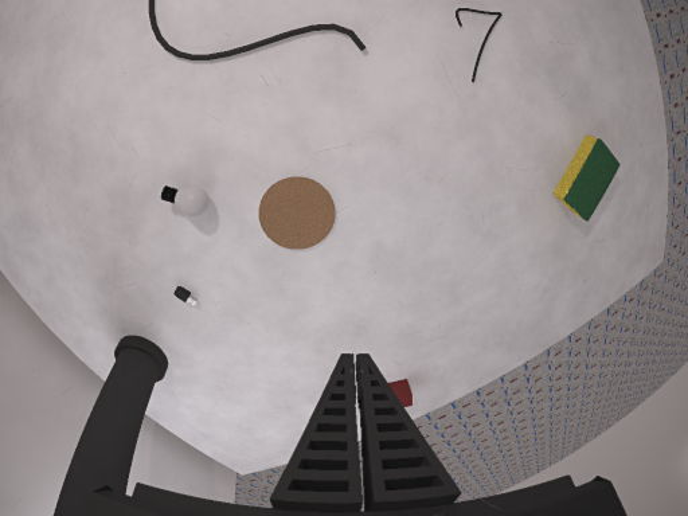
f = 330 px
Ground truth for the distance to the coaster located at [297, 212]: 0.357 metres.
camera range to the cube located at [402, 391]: 0.495 metres
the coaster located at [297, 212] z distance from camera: 0.357 metres
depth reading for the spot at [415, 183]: 0.359 metres
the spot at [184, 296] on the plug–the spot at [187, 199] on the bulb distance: 0.138 metres
